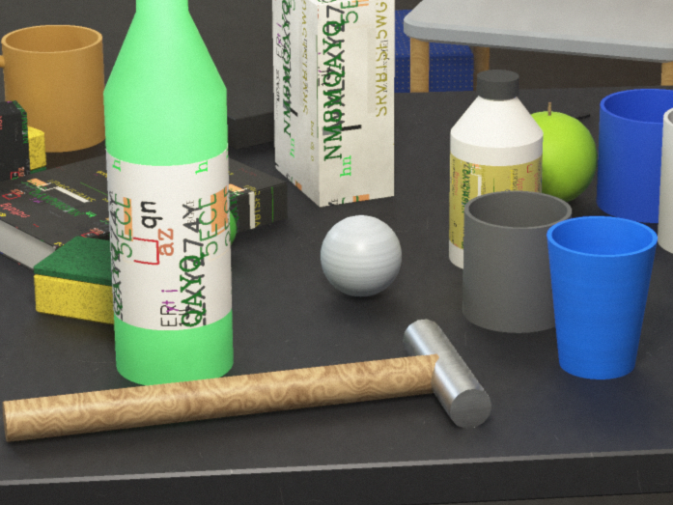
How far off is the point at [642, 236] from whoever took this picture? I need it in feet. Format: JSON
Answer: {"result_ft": 4.8}
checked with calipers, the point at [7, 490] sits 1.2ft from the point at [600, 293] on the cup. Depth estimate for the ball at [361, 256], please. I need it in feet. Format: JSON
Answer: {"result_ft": 4.8}
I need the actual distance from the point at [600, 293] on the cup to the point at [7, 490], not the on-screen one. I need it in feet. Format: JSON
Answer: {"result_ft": 1.2}
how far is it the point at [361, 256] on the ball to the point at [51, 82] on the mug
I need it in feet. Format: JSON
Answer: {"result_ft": 1.3}
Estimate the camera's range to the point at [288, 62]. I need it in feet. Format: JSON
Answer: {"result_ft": 5.5}
